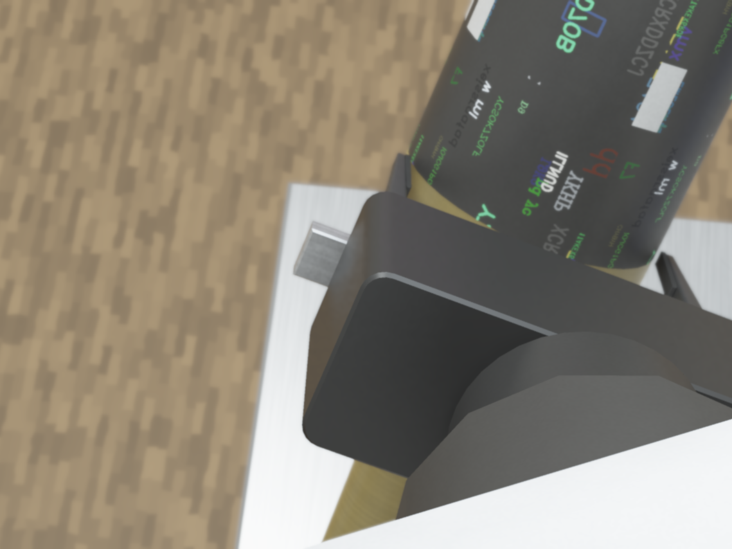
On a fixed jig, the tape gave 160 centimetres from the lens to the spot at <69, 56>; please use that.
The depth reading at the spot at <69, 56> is 160 centimetres.
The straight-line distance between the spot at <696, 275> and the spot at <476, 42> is 25 centimetres.
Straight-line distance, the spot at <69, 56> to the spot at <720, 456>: 138.1 centimetres.
